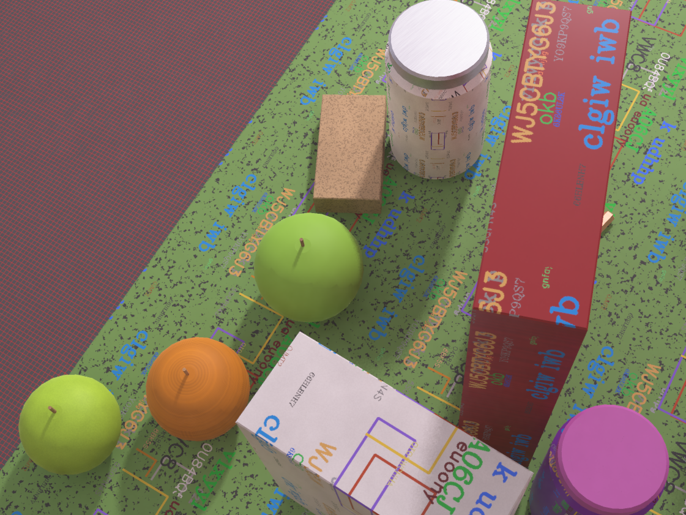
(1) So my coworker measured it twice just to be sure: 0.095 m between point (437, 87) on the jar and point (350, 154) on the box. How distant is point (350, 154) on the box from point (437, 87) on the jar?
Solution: 0.095 m
